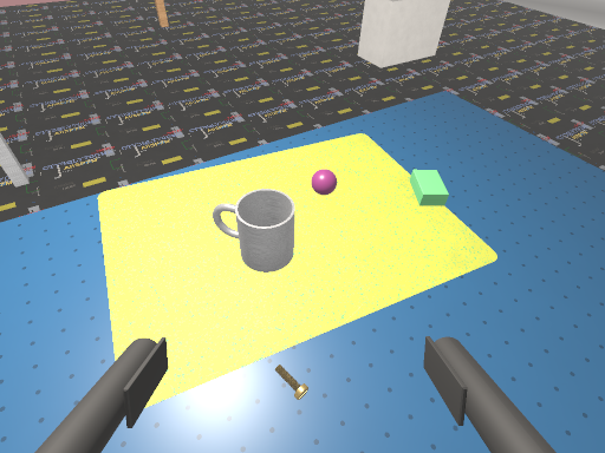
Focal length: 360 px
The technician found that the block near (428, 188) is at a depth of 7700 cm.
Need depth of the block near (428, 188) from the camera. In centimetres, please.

I think there's been a mix-up: it looks like 54.4 cm, not 7700 cm.

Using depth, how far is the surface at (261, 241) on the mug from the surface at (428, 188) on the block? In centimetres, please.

~28.2 cm

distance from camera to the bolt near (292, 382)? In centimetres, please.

Approximately 34.6 cm.

